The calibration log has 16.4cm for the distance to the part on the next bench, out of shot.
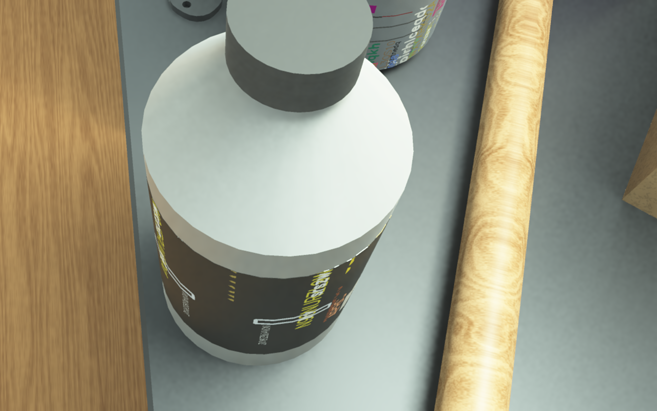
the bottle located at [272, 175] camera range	15.9cm
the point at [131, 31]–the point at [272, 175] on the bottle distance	18.4cm
